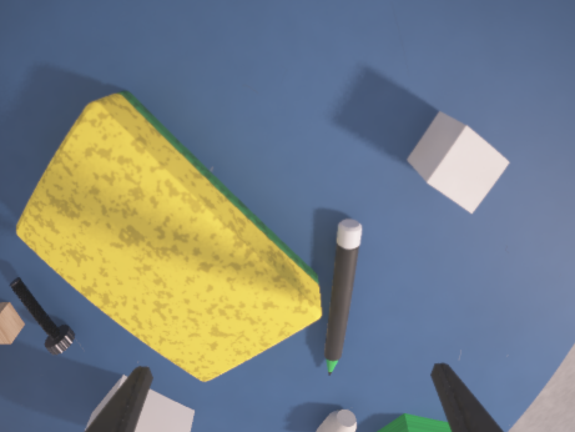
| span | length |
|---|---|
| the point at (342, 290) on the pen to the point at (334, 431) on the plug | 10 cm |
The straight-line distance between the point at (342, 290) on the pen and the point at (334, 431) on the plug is 10 cm.
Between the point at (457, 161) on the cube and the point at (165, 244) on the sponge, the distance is 9 cm.
